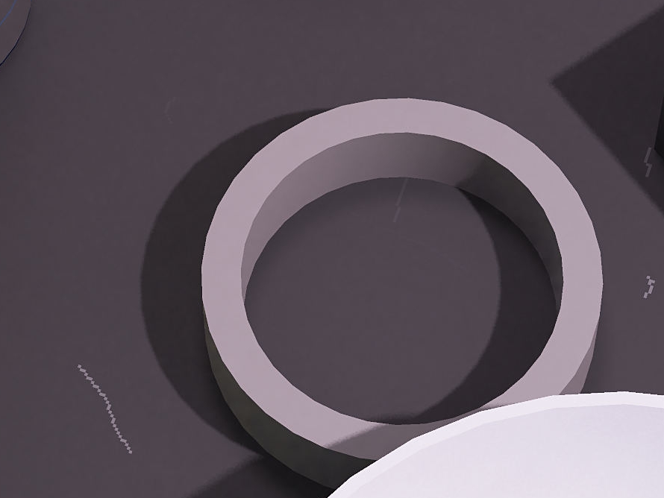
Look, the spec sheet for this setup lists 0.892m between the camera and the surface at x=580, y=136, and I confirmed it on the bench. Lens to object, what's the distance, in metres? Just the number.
0.892
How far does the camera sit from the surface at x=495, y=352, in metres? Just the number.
0.867
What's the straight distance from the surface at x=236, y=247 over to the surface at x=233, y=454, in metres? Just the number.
0.05
